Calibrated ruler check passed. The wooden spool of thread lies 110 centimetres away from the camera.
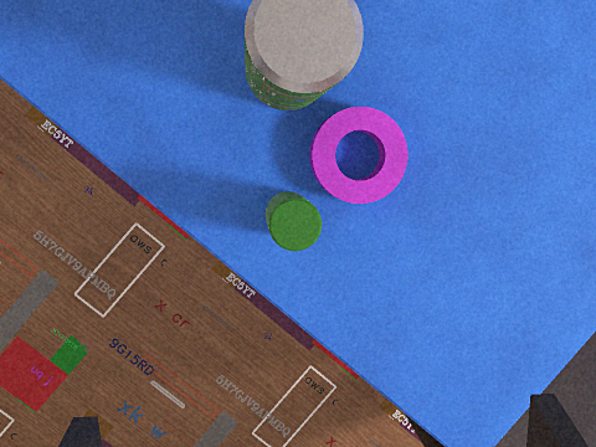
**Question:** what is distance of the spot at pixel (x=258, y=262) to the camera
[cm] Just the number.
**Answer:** 43

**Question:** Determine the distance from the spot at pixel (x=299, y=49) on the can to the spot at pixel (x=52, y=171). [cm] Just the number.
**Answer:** 91.3

